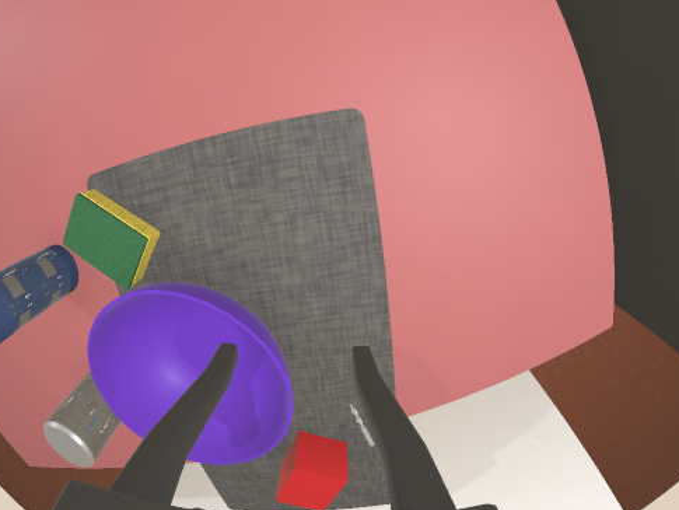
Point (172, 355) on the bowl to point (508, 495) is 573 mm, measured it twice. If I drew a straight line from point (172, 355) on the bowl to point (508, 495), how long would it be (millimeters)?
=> 573
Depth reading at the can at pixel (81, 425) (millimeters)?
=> 246
